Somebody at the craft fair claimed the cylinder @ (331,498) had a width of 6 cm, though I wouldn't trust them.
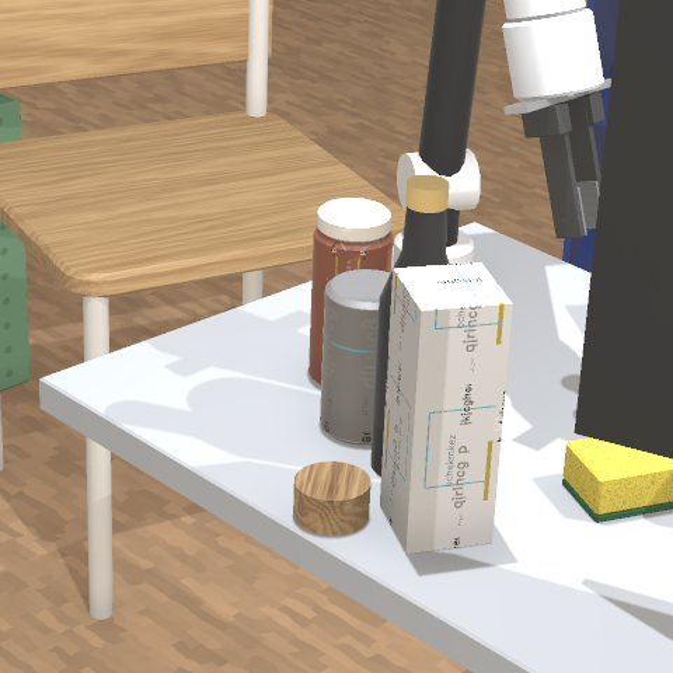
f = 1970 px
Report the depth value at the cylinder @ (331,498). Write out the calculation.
True span ≈ 5.3 cm
Edge pixels: (293, 498), (369, 498)
Span in pixels = 369 - 293 = 76 px
Depth = focal length × true span / span in pixels = 1970 × 5.3 / 76 = 137.4 cm
